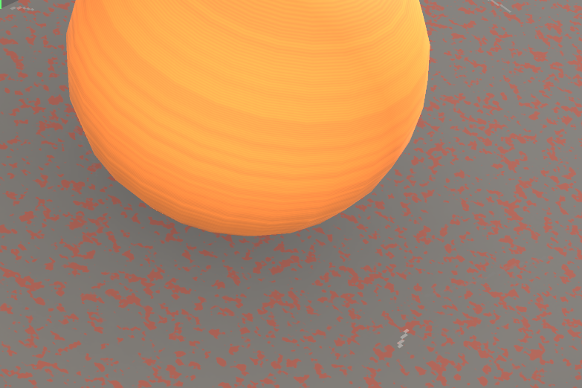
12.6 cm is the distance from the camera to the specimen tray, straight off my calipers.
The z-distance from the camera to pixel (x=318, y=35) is 47.8 cm.
